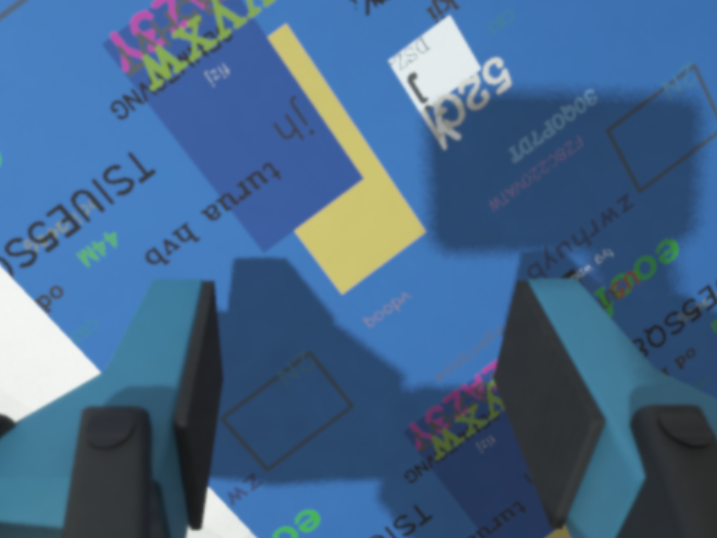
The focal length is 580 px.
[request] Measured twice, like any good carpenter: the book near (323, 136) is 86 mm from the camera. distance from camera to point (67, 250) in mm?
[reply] About 81 mm
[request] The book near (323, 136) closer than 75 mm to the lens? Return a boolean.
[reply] False
